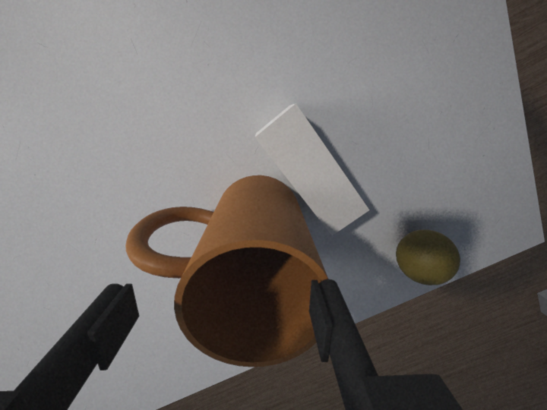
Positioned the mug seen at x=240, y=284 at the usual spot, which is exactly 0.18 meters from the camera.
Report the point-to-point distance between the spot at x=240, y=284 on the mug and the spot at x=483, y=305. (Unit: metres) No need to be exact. ~1.74 meters.
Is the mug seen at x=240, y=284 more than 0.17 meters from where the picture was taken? Yes.
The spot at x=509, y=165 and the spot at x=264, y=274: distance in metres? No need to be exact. ~0.23 meters.
